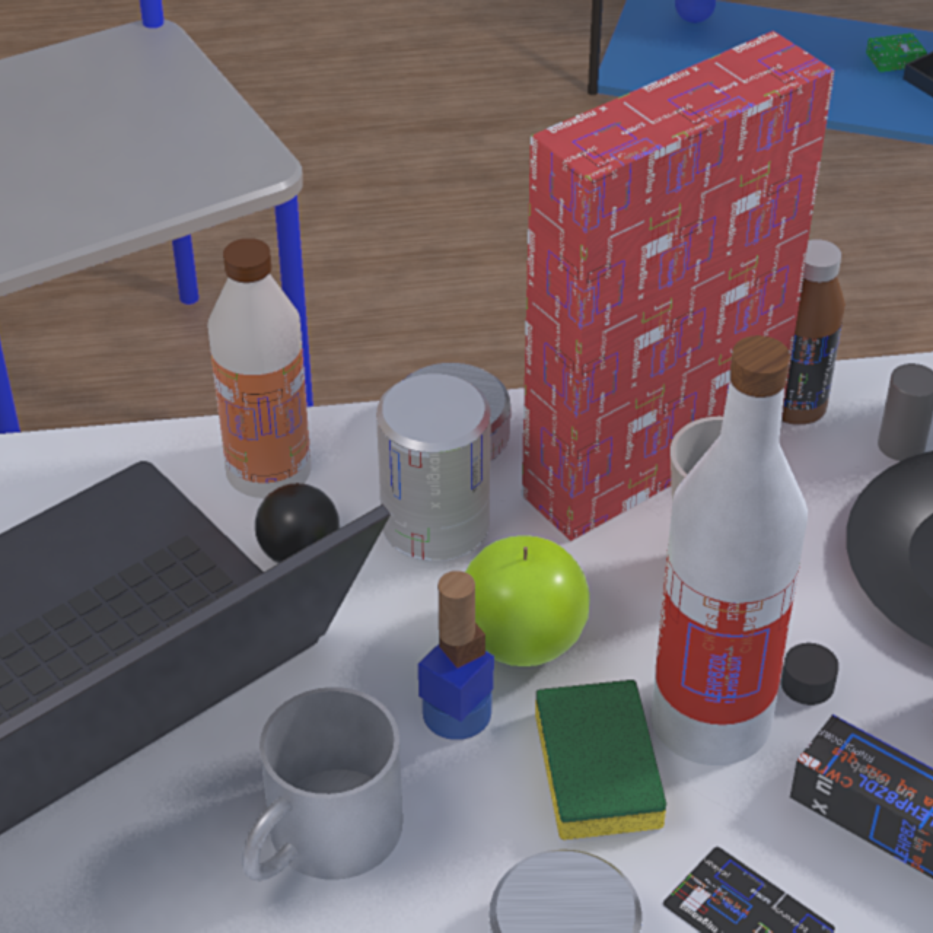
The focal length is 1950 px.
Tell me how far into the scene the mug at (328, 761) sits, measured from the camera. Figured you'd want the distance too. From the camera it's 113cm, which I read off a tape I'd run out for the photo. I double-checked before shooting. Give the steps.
Depth = 113.0 cm (from the question)
There's nothing to calculate: the depth is 113.0 cm.
